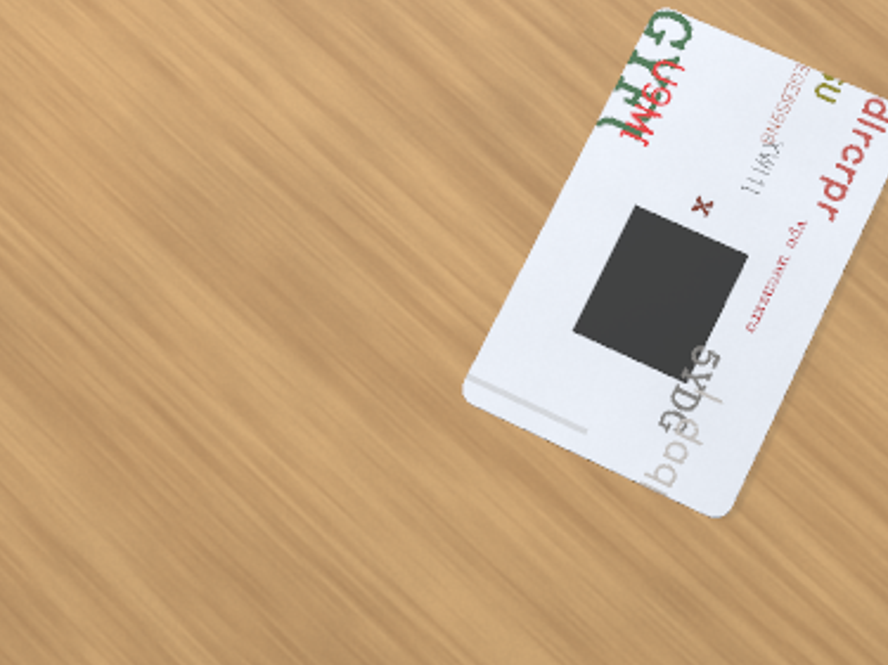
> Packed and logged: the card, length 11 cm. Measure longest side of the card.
11 cm
